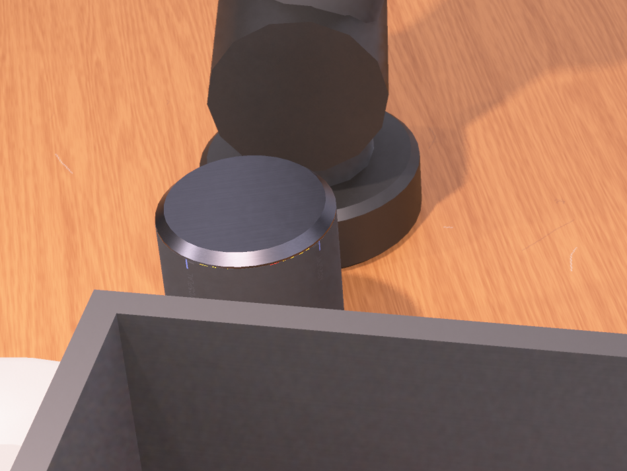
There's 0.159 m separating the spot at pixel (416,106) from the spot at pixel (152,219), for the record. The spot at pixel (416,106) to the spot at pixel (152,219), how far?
0.159 m
